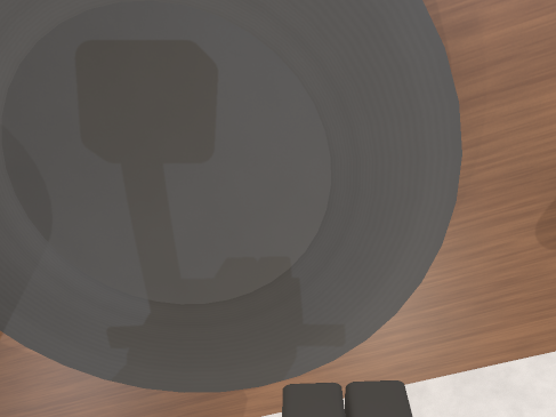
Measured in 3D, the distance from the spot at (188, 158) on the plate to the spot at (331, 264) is 8 cm.
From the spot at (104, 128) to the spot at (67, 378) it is 15.8 cm.
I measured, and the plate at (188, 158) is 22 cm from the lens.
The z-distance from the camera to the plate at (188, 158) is 22 cm.
